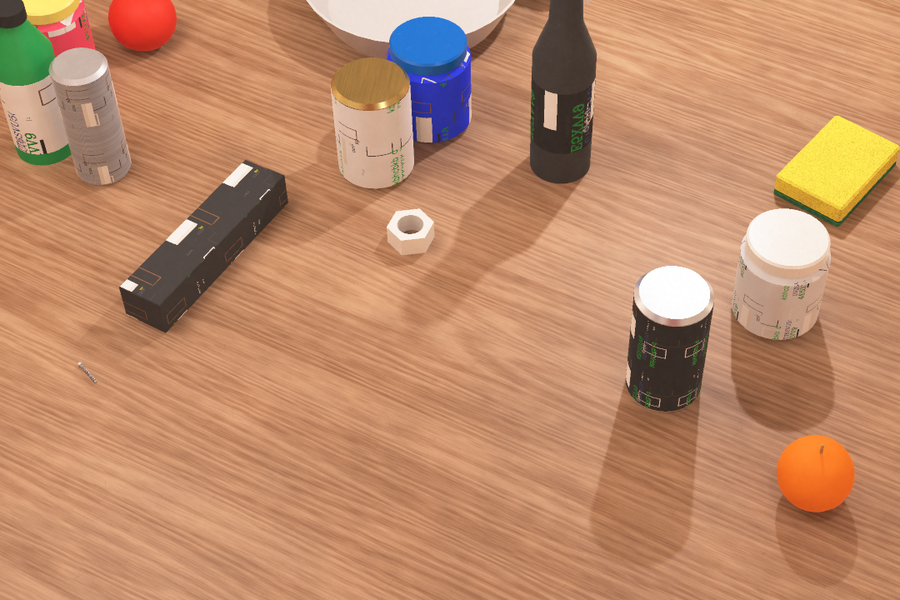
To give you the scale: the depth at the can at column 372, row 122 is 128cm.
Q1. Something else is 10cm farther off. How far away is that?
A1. 138cm.

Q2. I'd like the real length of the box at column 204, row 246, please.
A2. 17cm.

